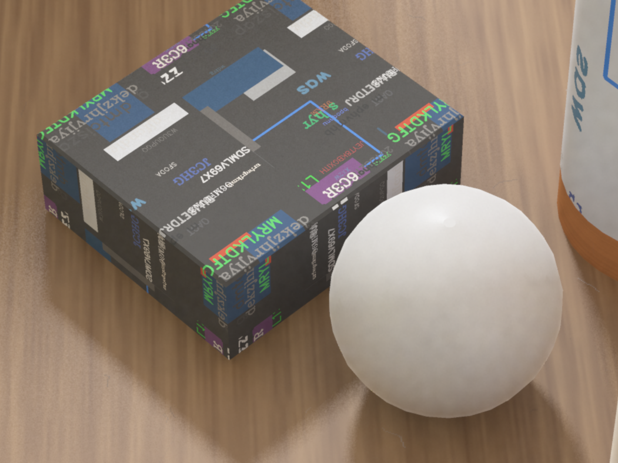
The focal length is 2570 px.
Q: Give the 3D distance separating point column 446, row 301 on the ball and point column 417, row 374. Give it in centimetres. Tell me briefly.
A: Around 2 cm, point to point.
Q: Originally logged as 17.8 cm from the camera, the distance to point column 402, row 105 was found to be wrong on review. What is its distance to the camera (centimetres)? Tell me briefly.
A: Close to 66.8 cm.
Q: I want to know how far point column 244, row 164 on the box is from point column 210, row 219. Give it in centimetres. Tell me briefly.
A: Straight line: 2 cm.
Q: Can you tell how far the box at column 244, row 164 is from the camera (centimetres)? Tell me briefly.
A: That's 65.5 cm.
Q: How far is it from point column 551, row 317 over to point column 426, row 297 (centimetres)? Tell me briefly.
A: 3.4 cm or so.
